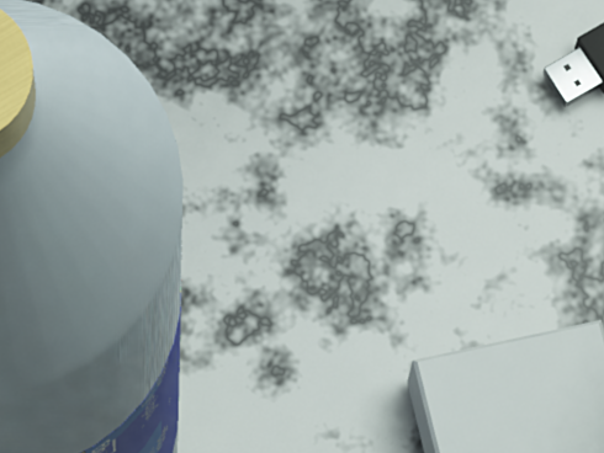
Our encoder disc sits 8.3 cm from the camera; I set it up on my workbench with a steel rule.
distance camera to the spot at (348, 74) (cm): 102.7
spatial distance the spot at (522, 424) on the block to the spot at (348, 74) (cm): 11.8
